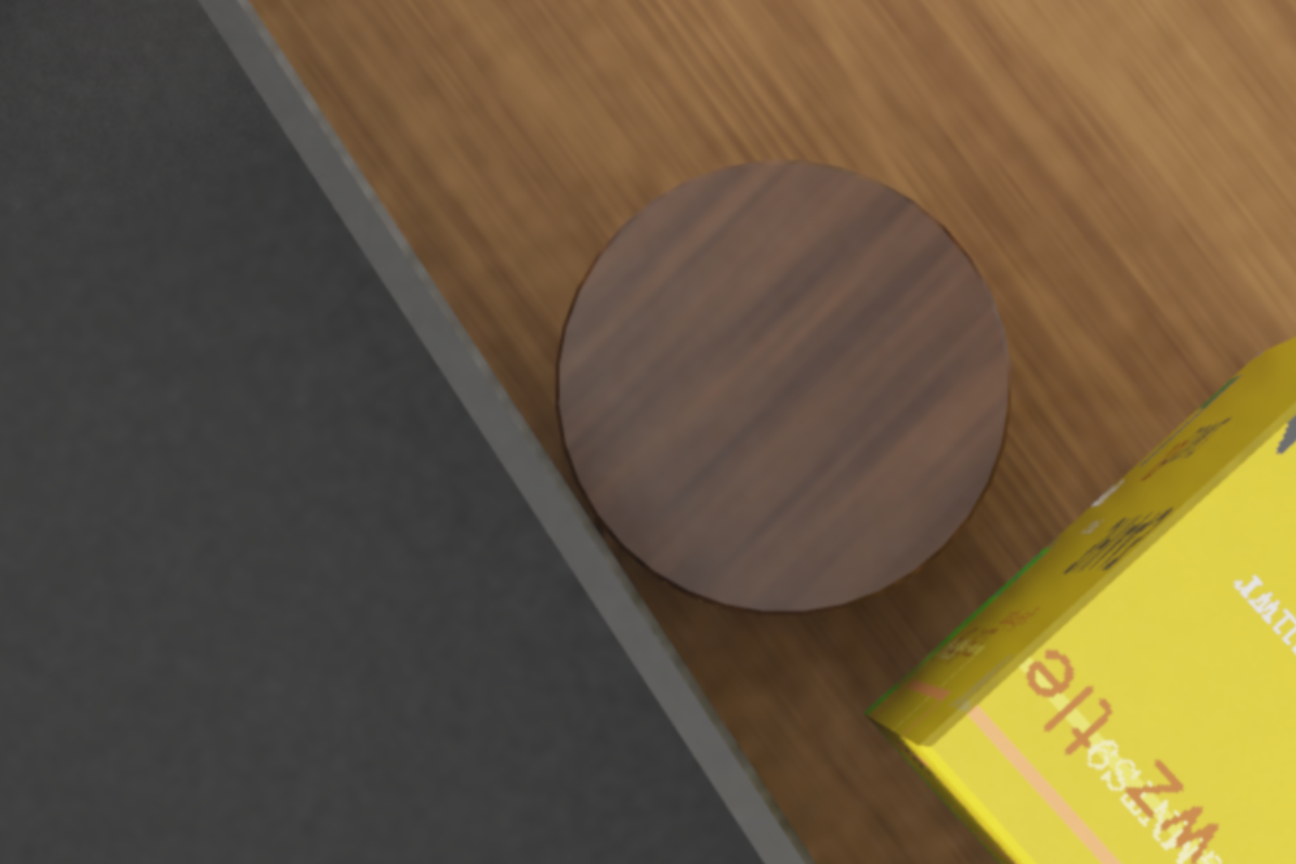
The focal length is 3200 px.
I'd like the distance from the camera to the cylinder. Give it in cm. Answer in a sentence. The depth at the cylinder is 35 cm.
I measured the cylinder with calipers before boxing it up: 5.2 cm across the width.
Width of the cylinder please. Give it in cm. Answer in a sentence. The cylinder measures 5.2 cm across.
